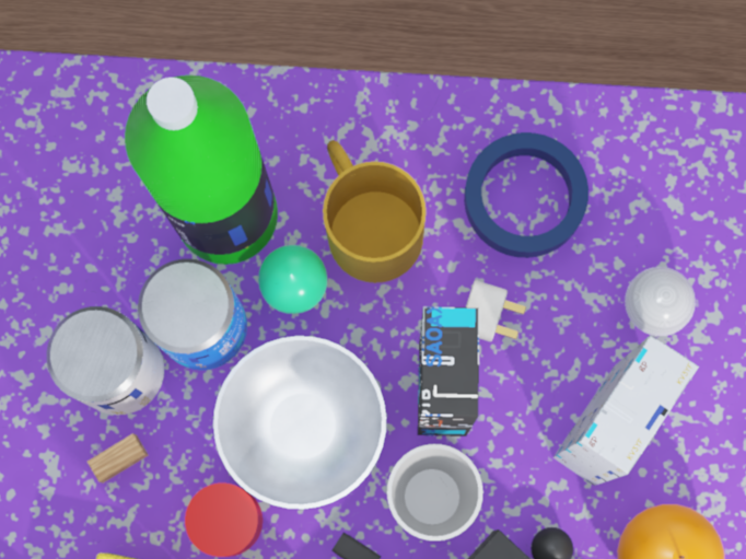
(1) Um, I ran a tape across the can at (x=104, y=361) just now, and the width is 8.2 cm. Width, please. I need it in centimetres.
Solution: 8.2
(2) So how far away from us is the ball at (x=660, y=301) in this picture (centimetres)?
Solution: 129.3
